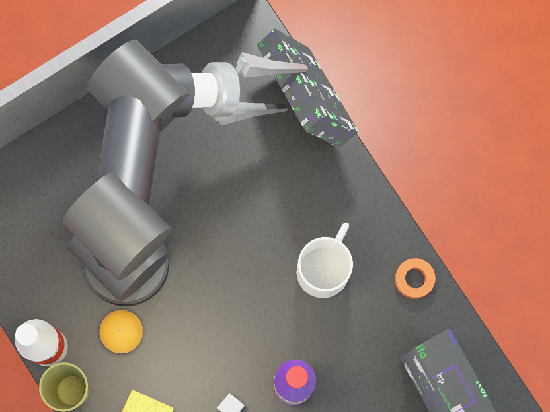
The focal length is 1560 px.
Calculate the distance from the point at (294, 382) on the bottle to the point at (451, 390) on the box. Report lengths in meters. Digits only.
0.22
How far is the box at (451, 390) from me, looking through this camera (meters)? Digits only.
2.17
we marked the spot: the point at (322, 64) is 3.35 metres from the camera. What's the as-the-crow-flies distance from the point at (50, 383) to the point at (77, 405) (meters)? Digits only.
0.08
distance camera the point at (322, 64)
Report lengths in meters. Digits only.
3.35
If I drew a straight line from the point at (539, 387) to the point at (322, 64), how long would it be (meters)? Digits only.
0.82
